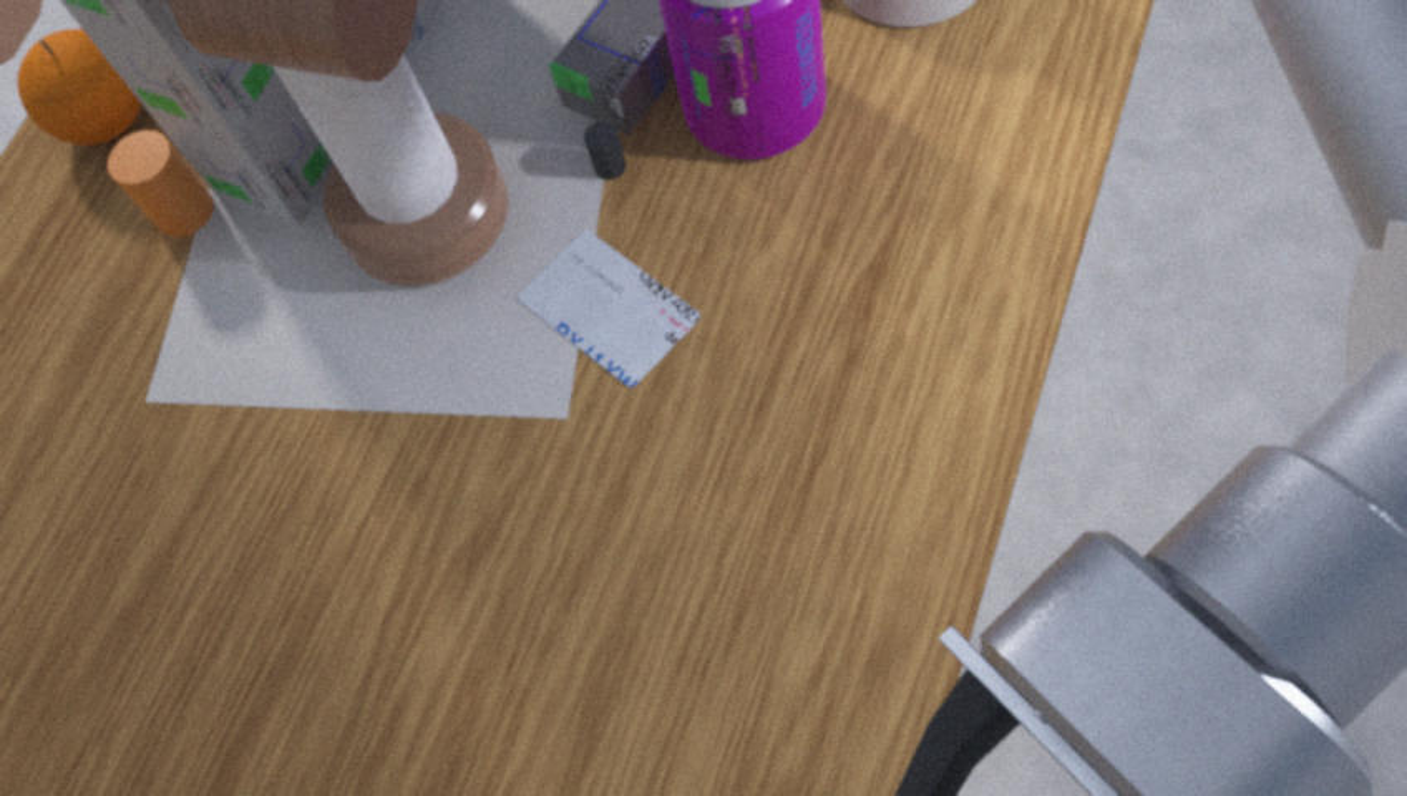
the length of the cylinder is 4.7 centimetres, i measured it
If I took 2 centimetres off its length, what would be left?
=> It works out to 2.7 centimetres.
